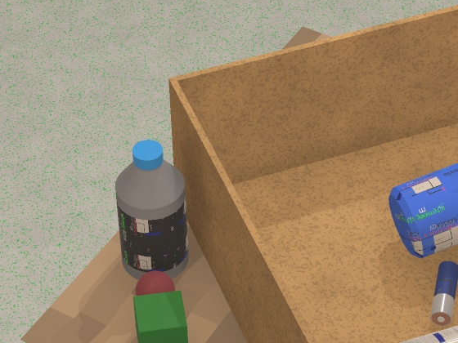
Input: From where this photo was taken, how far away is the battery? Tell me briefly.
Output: Depth: 1.64 metres.
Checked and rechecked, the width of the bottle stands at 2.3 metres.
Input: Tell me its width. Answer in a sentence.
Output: About 0.07 metres, going by the photo. Is 2.3 metres a typo?
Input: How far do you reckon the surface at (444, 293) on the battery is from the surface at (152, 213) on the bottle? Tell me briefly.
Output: ~0.3 metres
